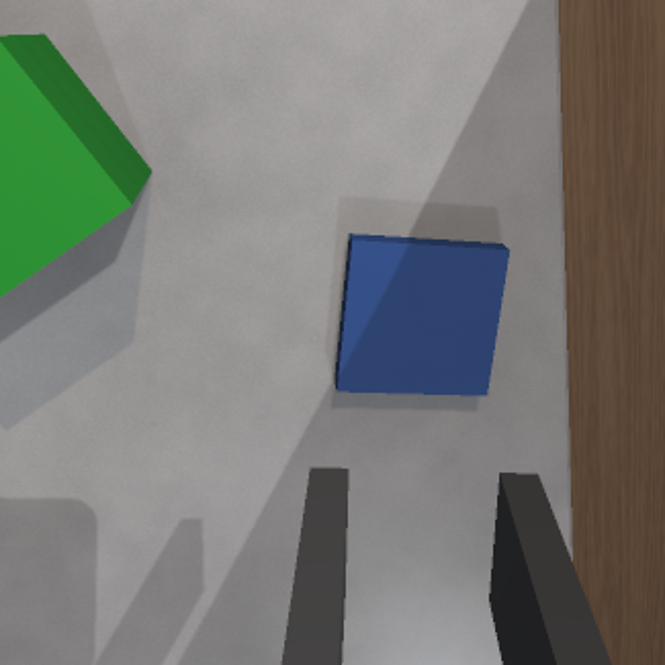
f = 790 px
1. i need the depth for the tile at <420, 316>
The tile at <420, 316> is at a depth of 0.25 metres.
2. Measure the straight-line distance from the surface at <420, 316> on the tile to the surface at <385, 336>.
The Euclidean distance from the surface at <420, 316> on the tile to the surface at <385, 336> measures 0.013 metres.
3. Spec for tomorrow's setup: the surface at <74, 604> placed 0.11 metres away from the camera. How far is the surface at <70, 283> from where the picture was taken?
The depth of the surface at <70, 283> is 0.242 metres.
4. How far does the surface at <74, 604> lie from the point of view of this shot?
The z-distance from the camera to the surface at <74, 604> is 0.283 metres.
